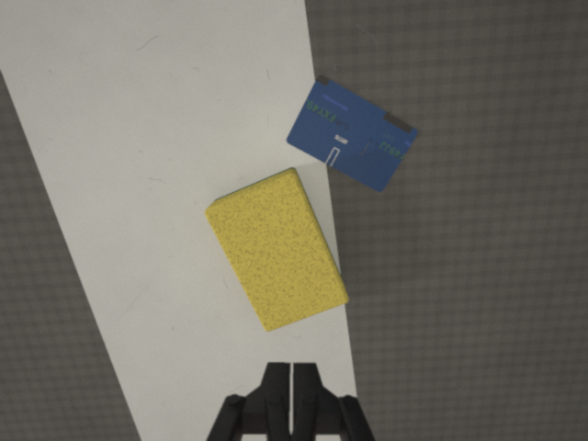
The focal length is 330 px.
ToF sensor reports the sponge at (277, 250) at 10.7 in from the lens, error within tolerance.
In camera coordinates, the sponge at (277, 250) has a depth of 10.7 in.
